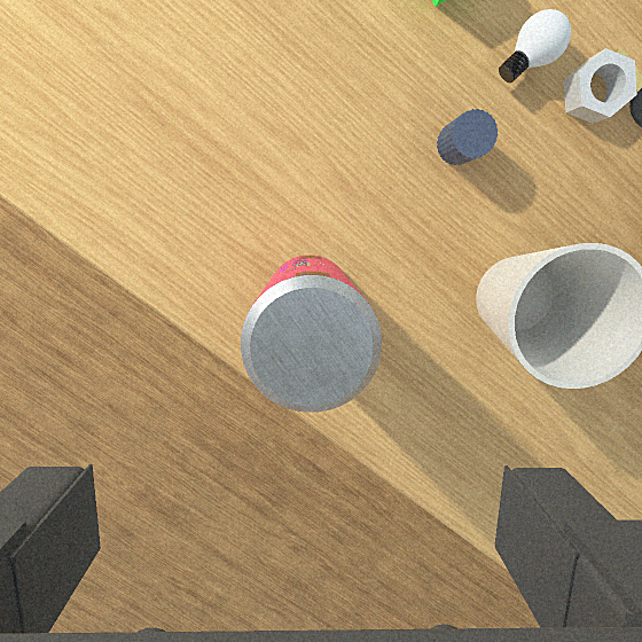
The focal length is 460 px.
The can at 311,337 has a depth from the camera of 0.168 meters.
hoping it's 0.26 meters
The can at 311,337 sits 0.168 meters from the camera.
